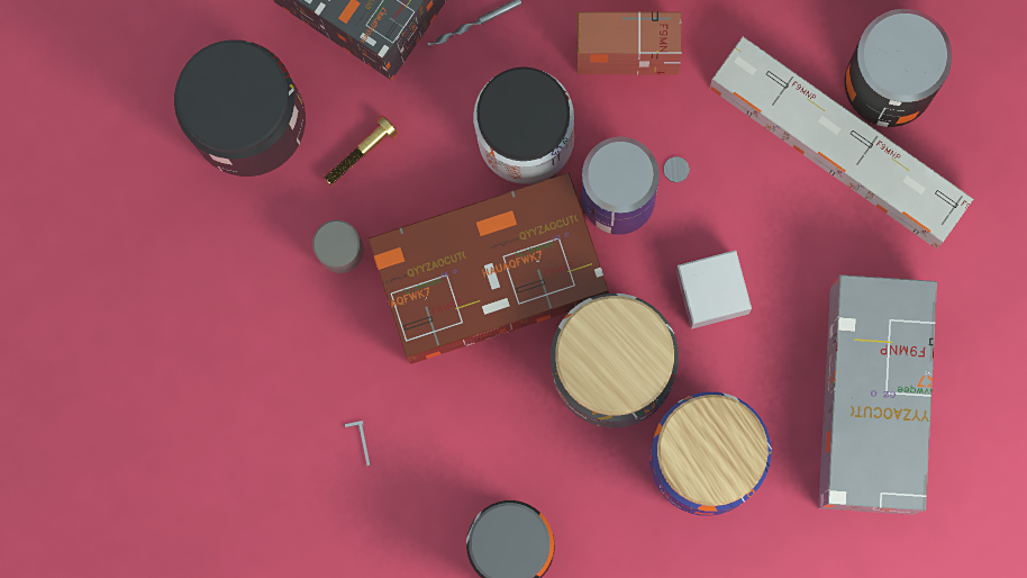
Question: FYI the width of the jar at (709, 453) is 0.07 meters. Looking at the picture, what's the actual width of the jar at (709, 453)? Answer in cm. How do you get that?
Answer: Physical size = 7.0 cm (from the question)
There's nothing to calculate: the width is 7.0 cm.
